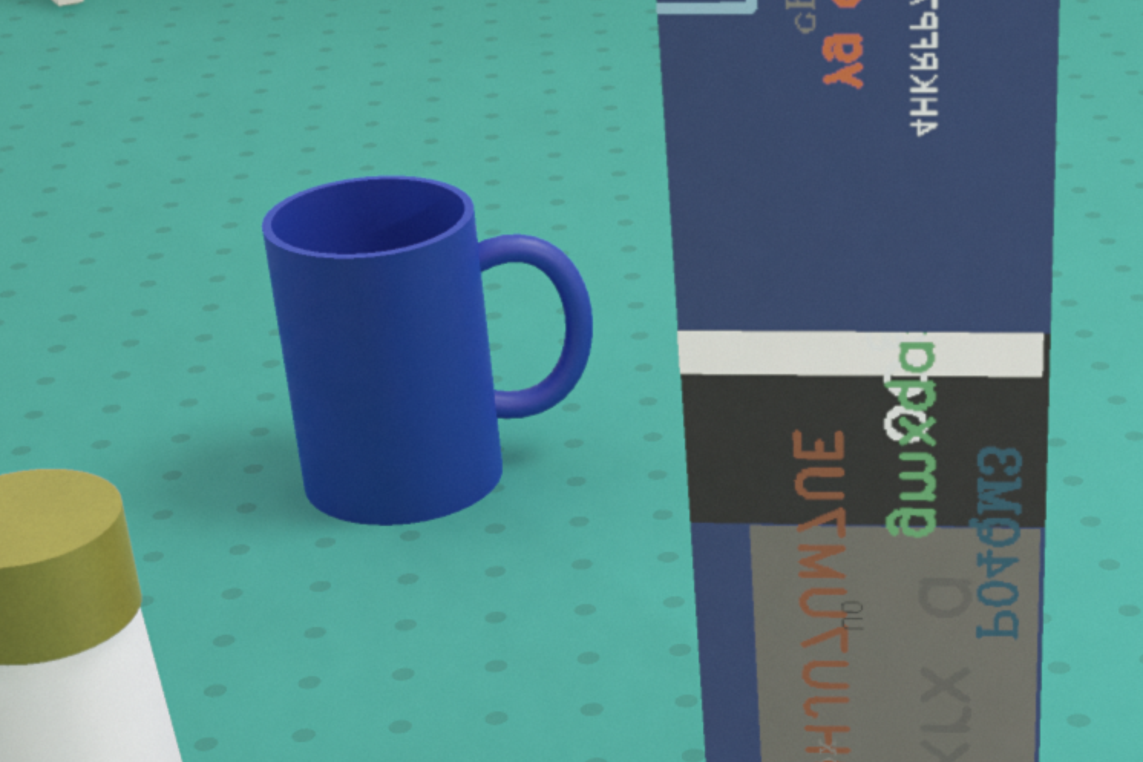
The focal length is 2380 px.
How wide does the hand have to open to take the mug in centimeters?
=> 10.5 cm.
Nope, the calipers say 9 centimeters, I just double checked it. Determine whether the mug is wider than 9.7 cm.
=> No.
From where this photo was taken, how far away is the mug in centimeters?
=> 67.1 cm.
